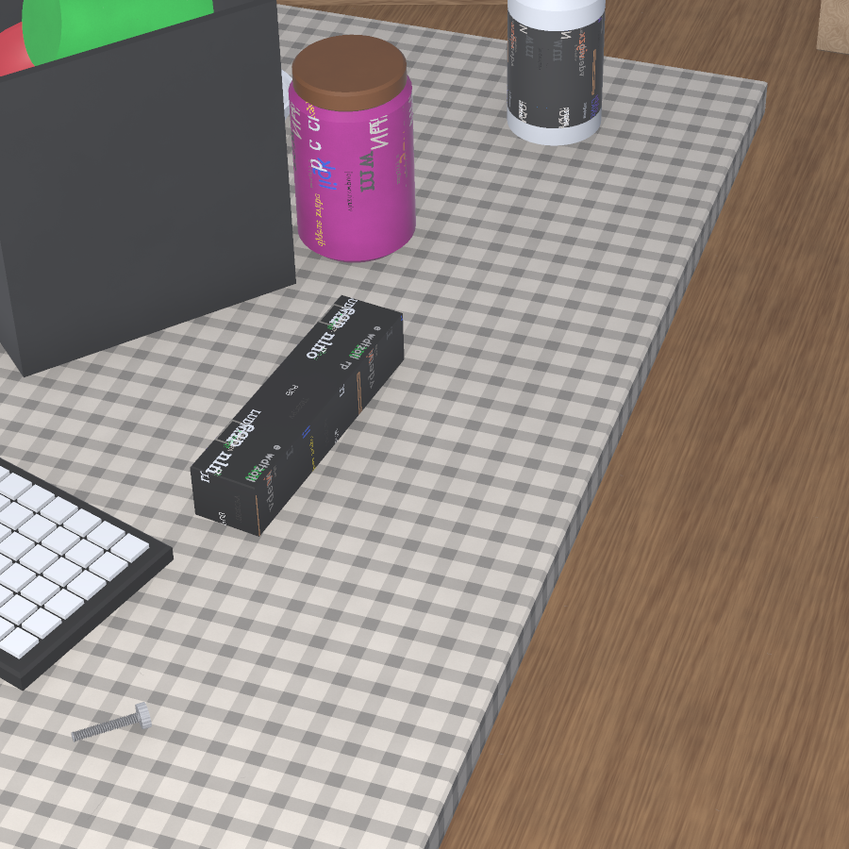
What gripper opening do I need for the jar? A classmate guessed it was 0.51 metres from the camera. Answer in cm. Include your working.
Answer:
Distance: about 154.5 cm
Opposite edges: (292, 151), (414, 145)
Size in pixels = sqrt((414 - 292)^2 + (151 - 145)^2) = 122 px
Focal length: about 2300 px
True size = distance * size in pixels / focal length = 154.5 * 122 / 2300 = 8.2 cm
